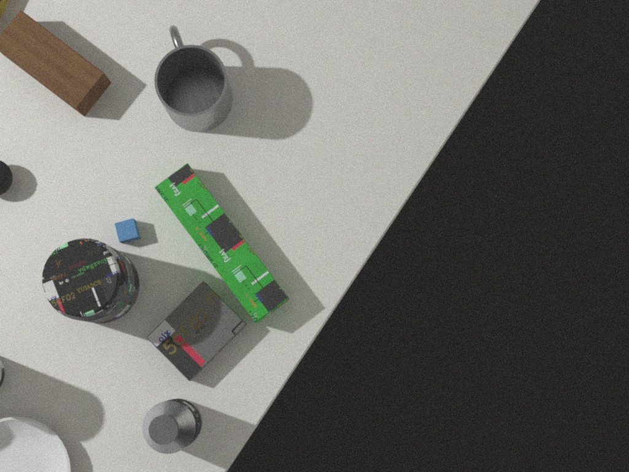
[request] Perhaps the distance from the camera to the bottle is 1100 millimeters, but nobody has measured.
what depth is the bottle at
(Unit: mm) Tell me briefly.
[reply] 1154 millimeters or so.
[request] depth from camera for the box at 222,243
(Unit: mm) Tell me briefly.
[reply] About 1270 millimeters.
